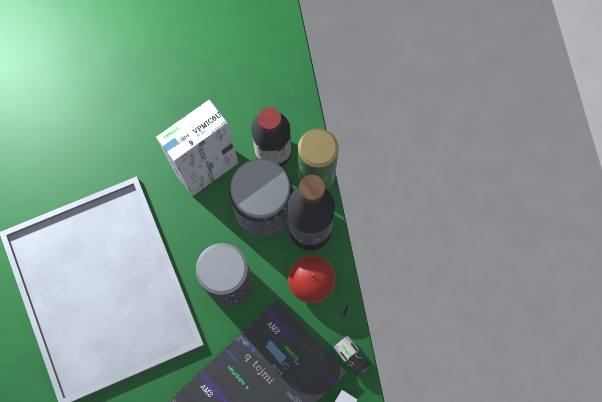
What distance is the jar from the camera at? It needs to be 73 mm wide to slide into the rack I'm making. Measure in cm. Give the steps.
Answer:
Actual span ~ 7.7 cm
Edge pixels: (229, 193), (288, 201)
Apparent span = sqrt((288 - 229)**2 + (201 - 193)**2) = 60 px
Focal length ~ 840 px
Distance = focal length * actual span / apparent span = 840 * 7.7 / 60 = 107.8 cm
